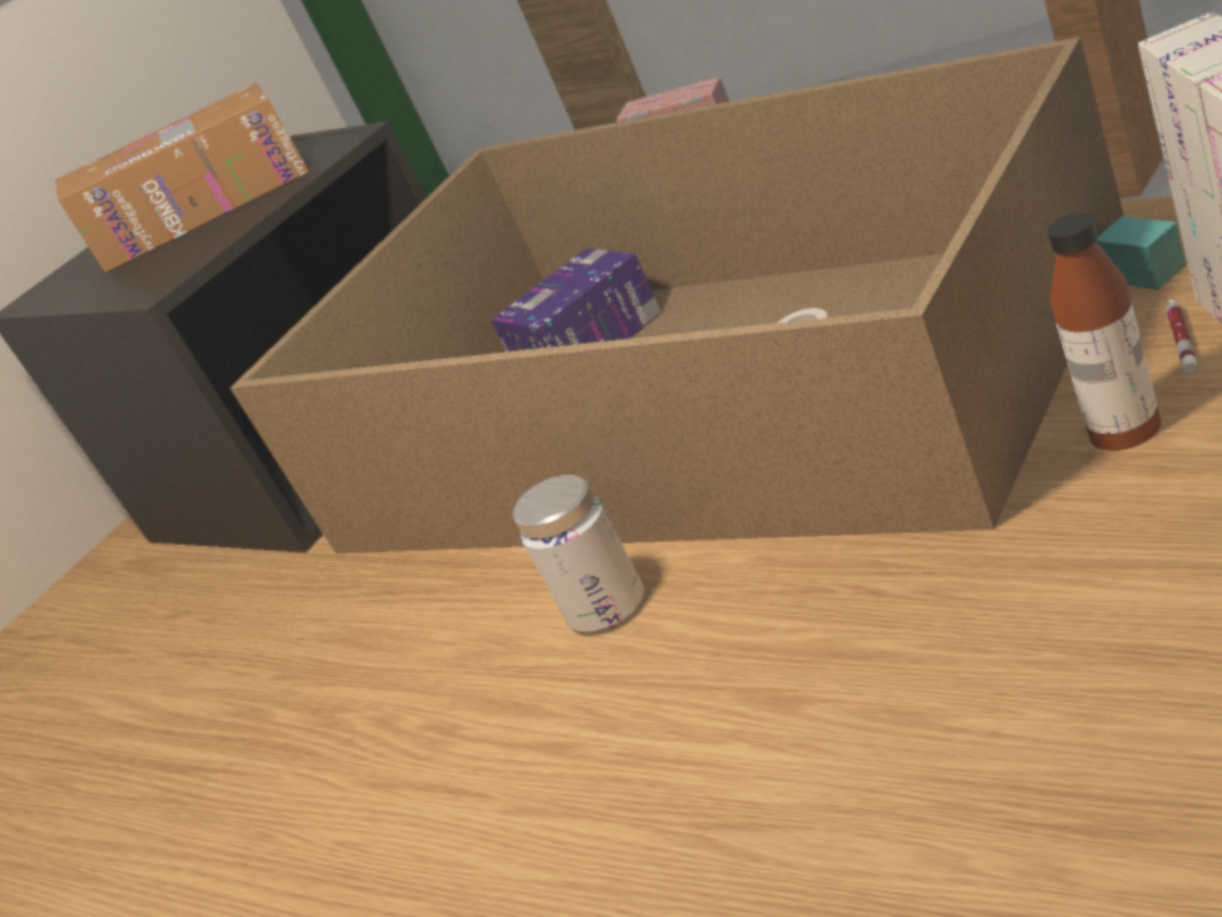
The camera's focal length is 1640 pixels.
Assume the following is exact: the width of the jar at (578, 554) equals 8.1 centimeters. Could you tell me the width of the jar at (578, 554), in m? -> 0.081
